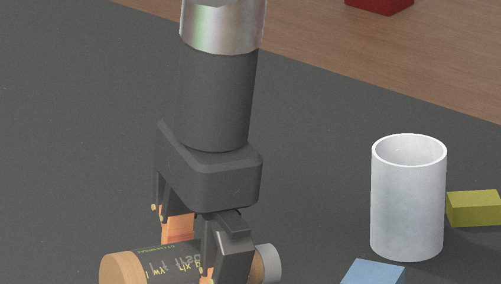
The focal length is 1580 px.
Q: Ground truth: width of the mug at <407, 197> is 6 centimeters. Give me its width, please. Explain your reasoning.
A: Real span = 6.0 cm, as given
So the width is 6.0 cm.
